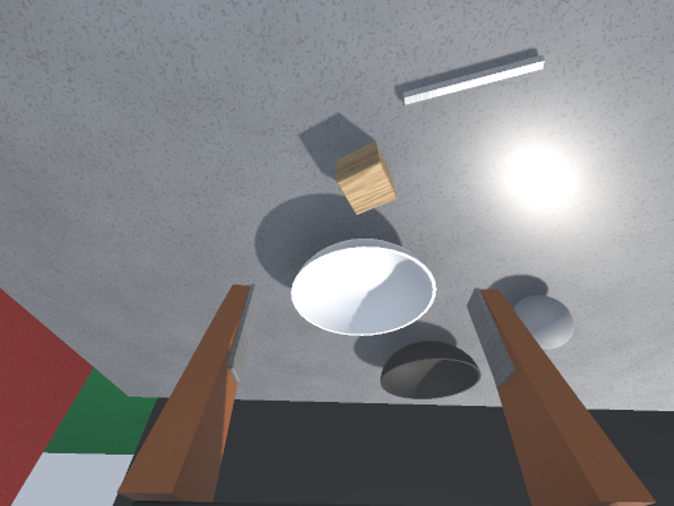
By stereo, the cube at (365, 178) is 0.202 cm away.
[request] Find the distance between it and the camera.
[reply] That 0.202 cm doesn't fit this picture. I'd estimate 0.202 metres.
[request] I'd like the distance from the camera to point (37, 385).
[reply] About 0.5 metres.
